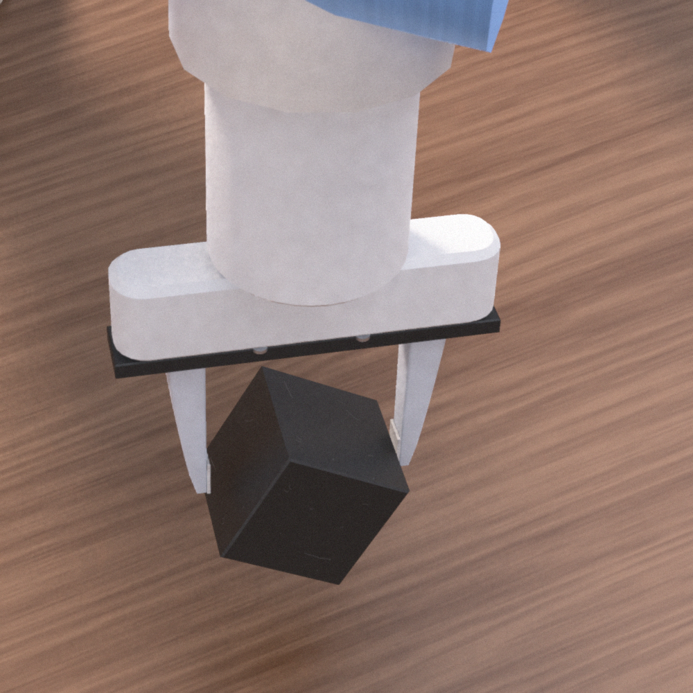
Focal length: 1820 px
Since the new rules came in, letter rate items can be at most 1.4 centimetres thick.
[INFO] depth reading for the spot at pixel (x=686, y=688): 71 centimetres
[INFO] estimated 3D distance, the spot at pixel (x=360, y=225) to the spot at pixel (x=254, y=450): 12 centimetres
